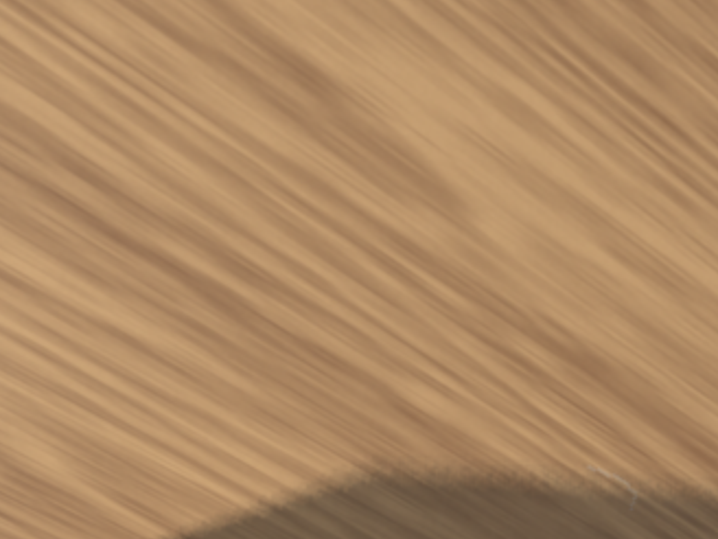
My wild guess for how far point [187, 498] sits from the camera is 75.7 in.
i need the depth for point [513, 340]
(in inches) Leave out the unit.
4.8
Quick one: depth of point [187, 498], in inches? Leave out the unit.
5.2
